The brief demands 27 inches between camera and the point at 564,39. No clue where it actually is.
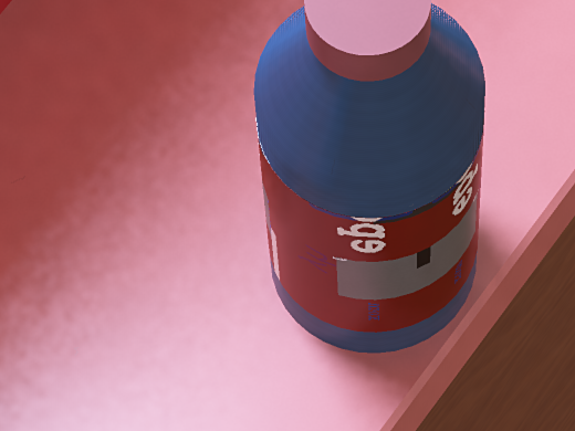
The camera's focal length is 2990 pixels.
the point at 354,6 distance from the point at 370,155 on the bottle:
1.6 inches
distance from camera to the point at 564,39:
34 inches
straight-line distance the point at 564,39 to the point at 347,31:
7 inches
